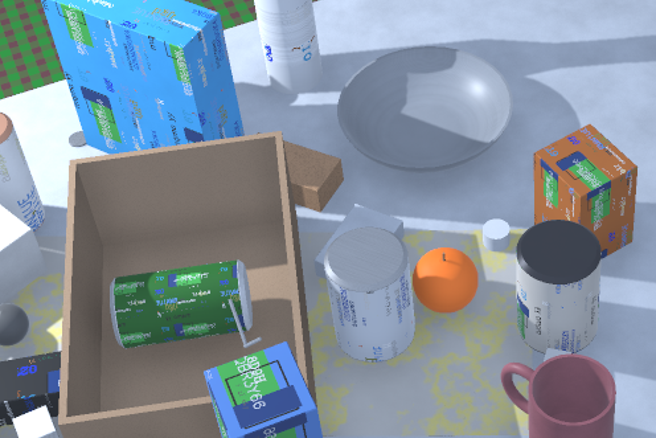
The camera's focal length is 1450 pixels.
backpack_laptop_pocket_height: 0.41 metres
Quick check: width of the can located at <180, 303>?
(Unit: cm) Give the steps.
Depth ≈ 131.7 cm
Edges: (175, 268), (185, 339)
Size in pixels = √((185 − 175)² + (339 − 268)²) = 72 px
Real size = depth × size in pixels / focal length = 131.7 × 72 / 1450 = 6.5 cm
